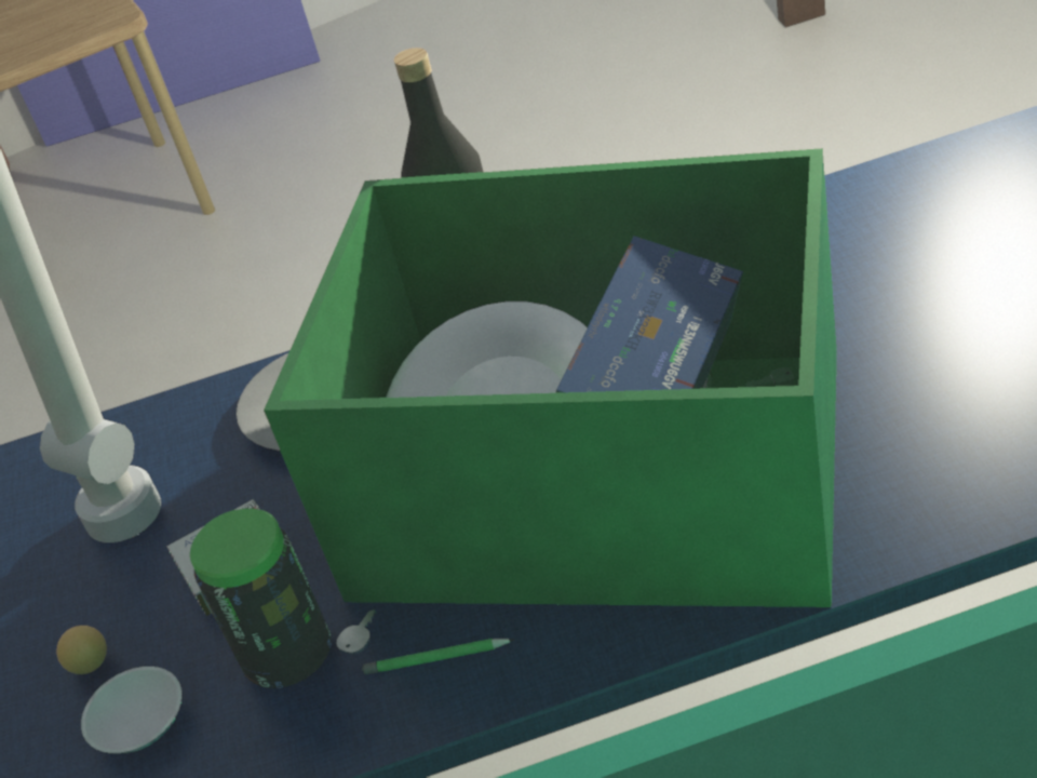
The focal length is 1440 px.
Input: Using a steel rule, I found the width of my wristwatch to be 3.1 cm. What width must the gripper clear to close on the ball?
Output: 3.8 cm
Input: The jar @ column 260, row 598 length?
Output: Estimated 14.8 cm.
